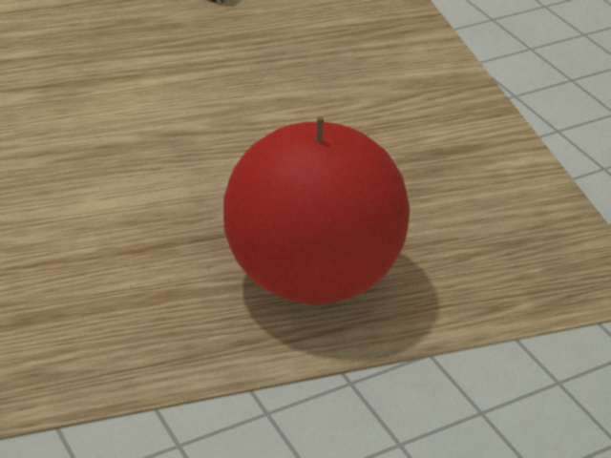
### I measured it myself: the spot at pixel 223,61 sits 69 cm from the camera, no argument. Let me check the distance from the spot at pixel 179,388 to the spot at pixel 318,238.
roughly 7.6 cm

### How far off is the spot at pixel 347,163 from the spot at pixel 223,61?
roughly 20.3 cm

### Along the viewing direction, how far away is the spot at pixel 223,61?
69 cm

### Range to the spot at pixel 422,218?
roughly 58.9 cm

